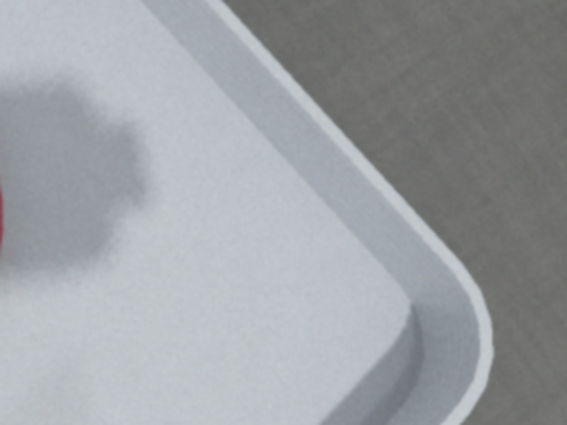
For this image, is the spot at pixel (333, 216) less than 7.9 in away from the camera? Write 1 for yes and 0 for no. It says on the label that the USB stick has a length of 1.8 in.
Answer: 0.
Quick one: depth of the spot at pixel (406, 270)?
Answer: 10.1 in.
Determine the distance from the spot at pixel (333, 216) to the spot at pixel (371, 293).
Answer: 0.9 in.
